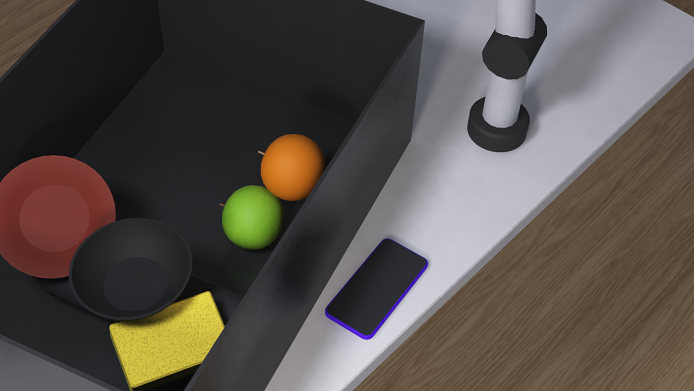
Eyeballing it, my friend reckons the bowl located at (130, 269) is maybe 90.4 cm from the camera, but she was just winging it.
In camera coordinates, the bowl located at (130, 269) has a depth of 117.5 cm.
